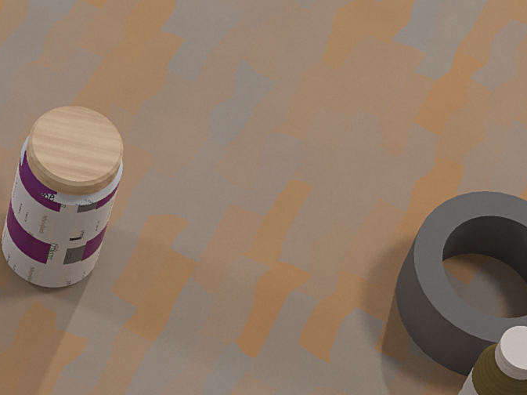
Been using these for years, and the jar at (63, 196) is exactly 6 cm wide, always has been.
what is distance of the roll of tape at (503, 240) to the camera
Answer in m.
1.72
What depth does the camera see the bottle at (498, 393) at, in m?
1.59
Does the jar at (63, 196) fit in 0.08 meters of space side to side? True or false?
true
